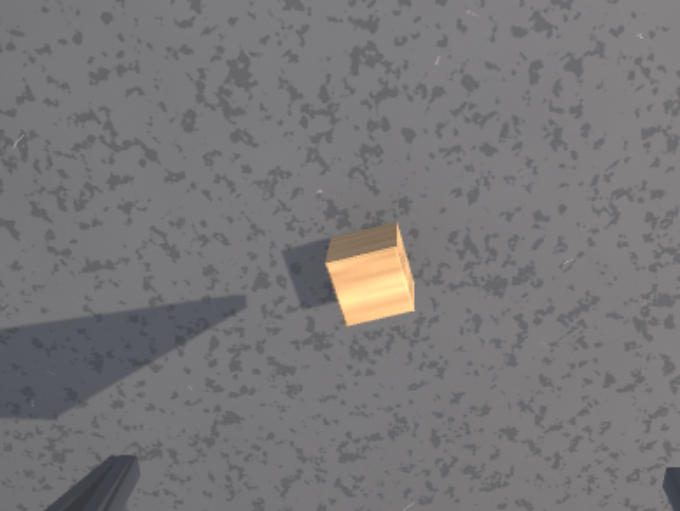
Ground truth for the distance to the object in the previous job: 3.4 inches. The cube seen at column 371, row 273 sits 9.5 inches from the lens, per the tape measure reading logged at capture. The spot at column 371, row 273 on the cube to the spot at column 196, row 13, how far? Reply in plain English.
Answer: The distance from the spot at column 371, row 273 on the cube to the spot at column 196, row 13 is 3.8 inches.
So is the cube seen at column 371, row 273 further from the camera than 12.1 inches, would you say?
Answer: No
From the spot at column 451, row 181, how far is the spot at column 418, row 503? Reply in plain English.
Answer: The spot at column 451, row 181 and the spot at column 418, row 503 are 5.6 inches apart.
